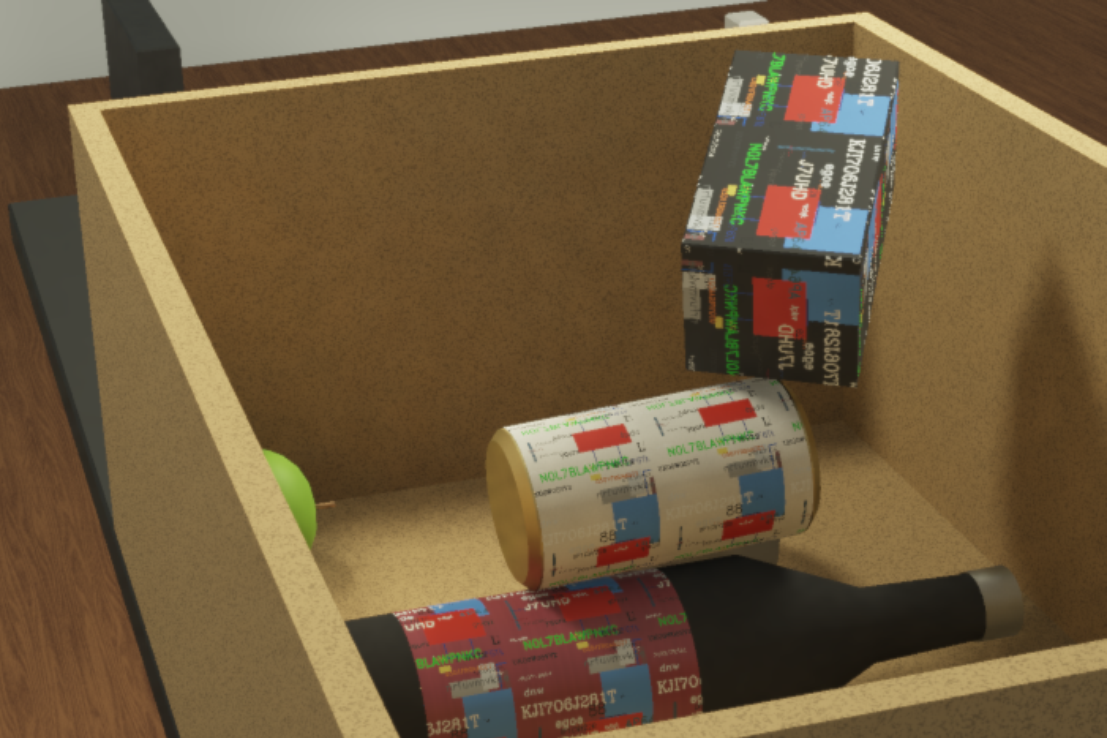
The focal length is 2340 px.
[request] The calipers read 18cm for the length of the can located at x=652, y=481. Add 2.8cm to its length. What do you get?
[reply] 20.8cm
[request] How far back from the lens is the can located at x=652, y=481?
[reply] Around 124.3cm
